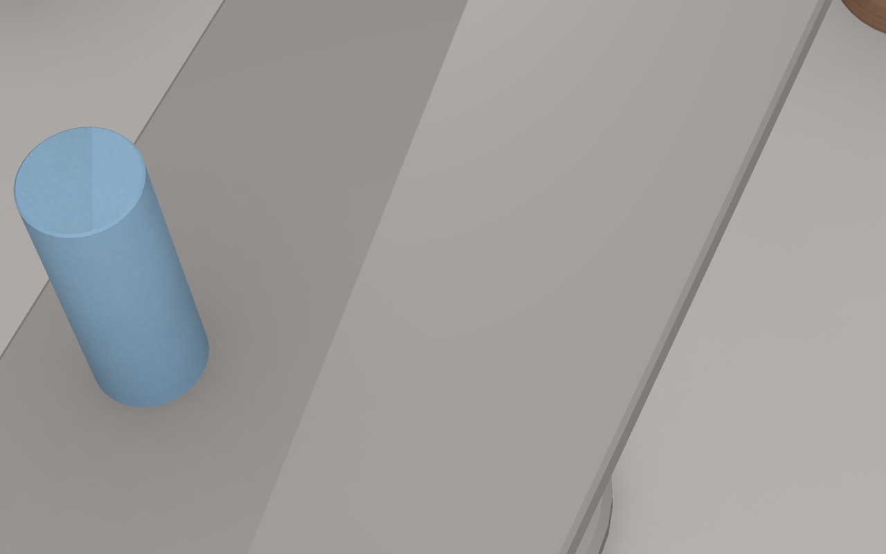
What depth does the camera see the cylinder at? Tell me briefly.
Somewhere near 37.2 cm.

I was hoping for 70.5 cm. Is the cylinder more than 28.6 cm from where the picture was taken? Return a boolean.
true

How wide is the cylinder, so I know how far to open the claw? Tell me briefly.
Looks like 2.1 cm.

